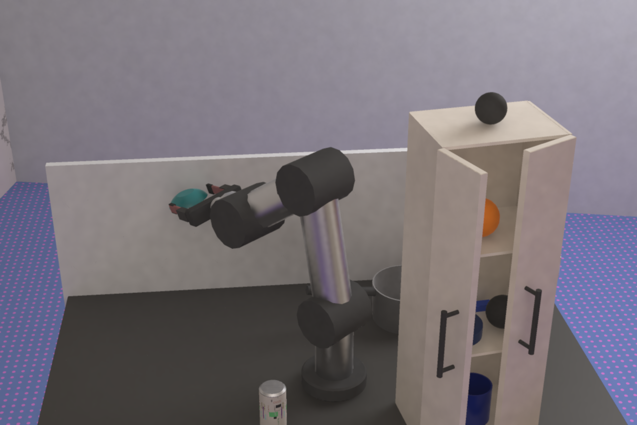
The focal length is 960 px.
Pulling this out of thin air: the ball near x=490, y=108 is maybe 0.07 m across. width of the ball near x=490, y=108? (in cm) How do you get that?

Distance from the camera ≈ 166.5 cm
Edge pixels: (475, 108), (507, 108)
Span in pixels = 507 - 475 = 32 px
Real span = distance from the camera × span in pixels / focal length = 166.5 × 32 / 960 = 5.5 cm
